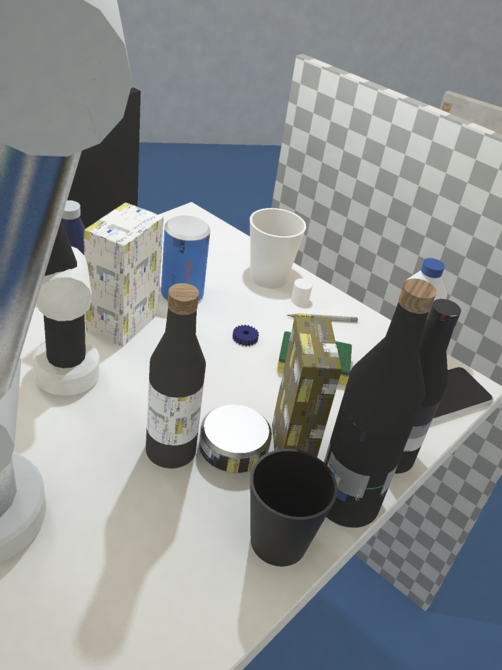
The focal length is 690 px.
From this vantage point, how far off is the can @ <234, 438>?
80.6 centimeters
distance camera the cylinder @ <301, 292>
106.9 centimeters
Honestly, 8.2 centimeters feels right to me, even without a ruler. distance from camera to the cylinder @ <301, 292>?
106.9 centimeters
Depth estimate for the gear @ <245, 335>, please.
99.6 centimeters
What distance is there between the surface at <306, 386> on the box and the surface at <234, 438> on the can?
13.3 centimeters
